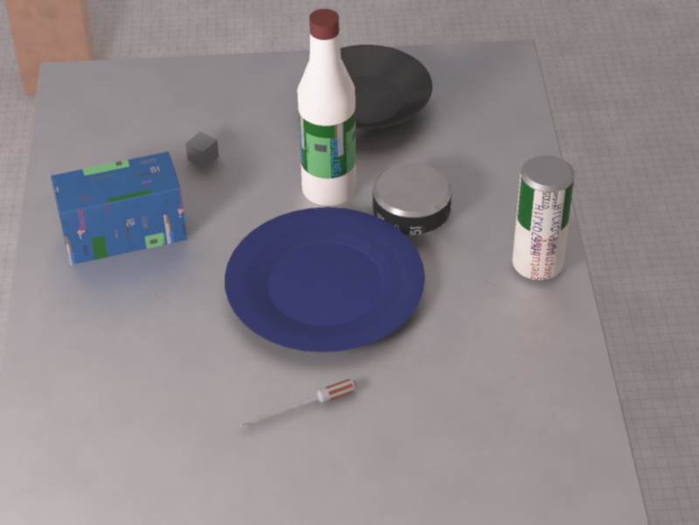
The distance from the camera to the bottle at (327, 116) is 1.6 m.
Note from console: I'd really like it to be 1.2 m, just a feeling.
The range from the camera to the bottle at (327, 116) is 1.6 m.
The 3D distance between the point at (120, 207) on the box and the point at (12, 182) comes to 1.3 m.
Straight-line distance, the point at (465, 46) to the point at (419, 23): 1.3 m.
